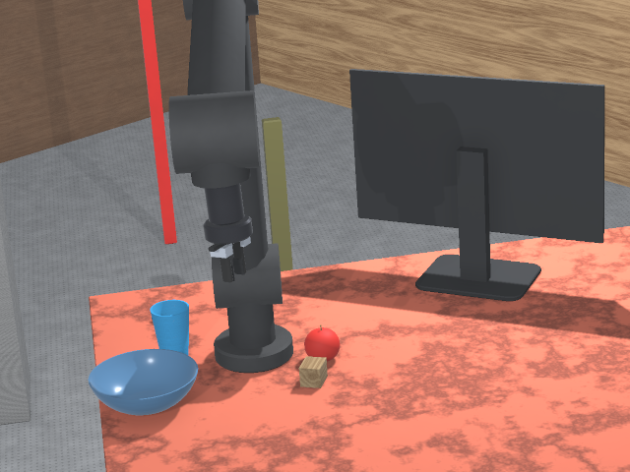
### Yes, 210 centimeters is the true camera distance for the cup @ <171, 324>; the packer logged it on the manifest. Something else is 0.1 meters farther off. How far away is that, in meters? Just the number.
2.2

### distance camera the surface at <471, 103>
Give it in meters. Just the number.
2.22

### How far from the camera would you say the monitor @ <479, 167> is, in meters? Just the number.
2.23

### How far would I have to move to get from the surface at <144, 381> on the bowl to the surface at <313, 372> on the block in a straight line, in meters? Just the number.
0.23

